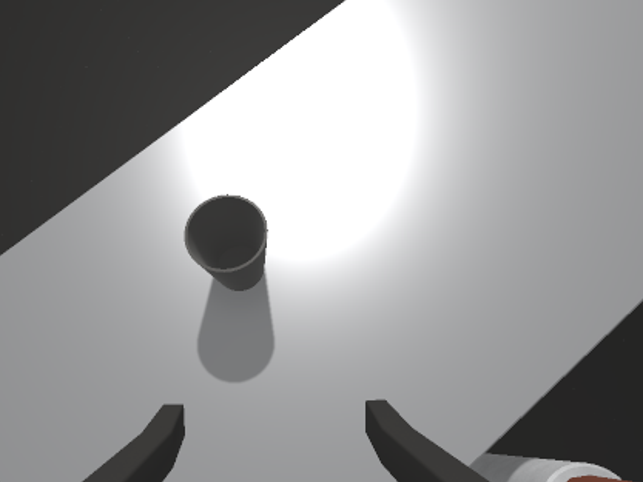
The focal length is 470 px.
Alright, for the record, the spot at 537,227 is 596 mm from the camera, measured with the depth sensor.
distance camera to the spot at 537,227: 596 mm.
